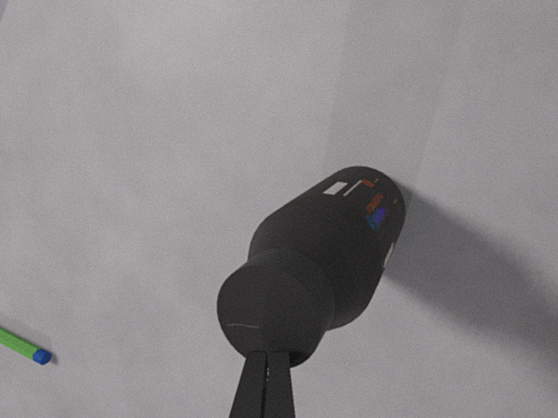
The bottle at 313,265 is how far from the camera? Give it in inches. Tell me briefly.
Estimated at 4.6 inches.

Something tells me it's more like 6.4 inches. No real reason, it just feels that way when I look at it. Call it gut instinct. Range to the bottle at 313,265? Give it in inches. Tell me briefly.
4.6 inches.

